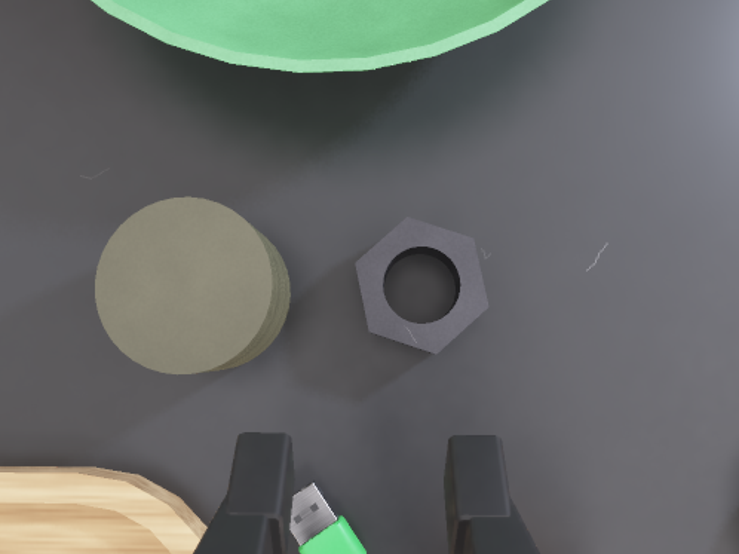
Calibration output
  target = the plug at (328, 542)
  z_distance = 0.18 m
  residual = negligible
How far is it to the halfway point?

0.09 m

